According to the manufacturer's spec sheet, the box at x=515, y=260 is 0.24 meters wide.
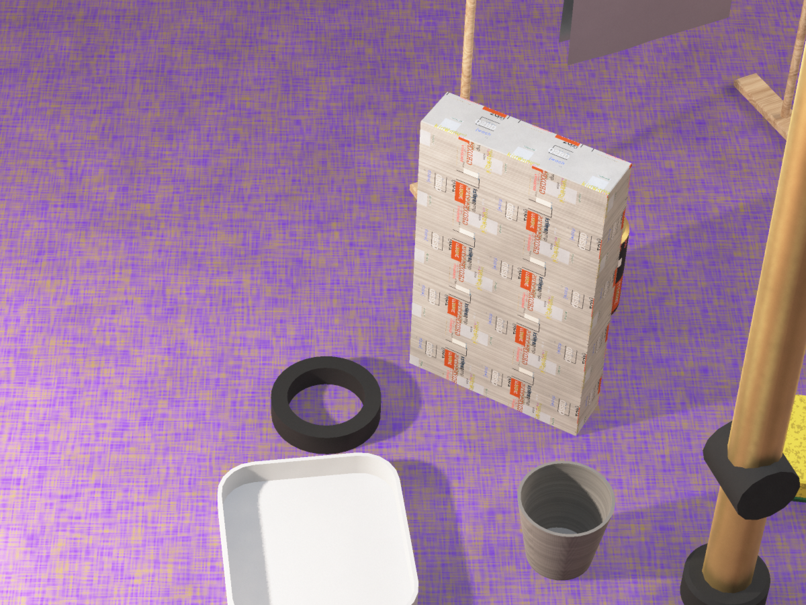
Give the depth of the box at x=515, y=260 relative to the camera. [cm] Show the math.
Actual span = 24.0 cm (given)
Edges: (414, 250), (615, 278)
Apparent span = sqrt((615 - 414)^2 + (278 - 250)^2) = 203 px
Focal length ≈ 2120 px
Depth = focal length * actual span / apparent span = 2120 * 24.0 / 203 = 250.6 cm
